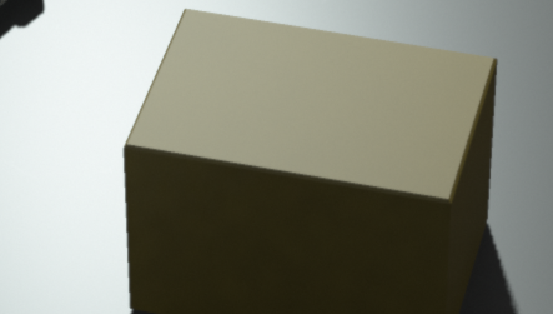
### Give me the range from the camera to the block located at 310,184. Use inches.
Around 21.7 inches

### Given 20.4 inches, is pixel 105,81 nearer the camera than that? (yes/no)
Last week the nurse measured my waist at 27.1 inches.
No

